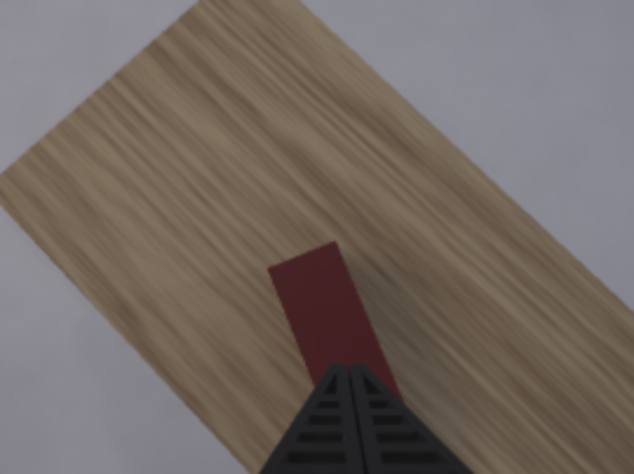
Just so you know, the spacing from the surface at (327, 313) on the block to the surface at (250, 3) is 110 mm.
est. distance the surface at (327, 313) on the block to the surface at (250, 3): 110 mm.
